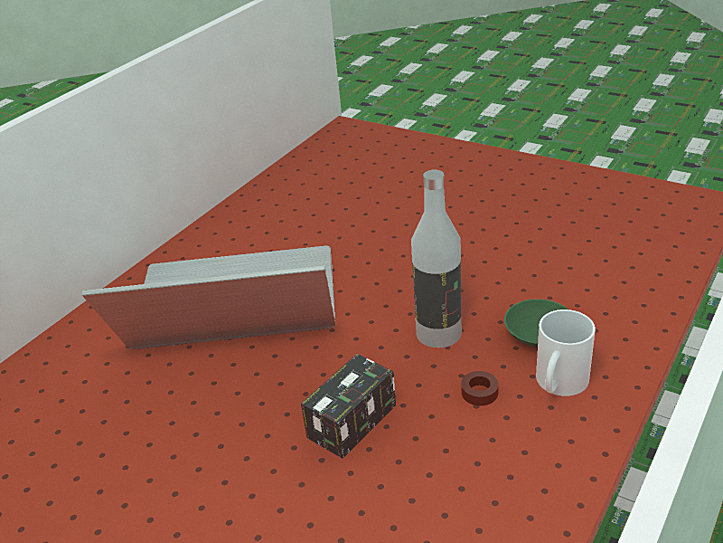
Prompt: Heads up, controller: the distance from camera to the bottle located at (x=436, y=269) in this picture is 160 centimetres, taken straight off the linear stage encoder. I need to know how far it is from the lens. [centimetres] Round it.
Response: 160 centimetres

